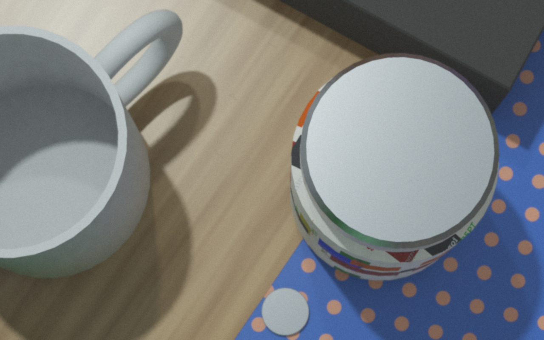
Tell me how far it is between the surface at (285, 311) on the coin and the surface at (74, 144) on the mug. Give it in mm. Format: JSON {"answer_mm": 109}
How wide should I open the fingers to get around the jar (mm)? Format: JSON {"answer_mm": 71}
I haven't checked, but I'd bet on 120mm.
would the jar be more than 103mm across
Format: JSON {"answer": false}
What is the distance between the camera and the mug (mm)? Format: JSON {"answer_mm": 527}
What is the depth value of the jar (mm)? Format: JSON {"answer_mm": 428}
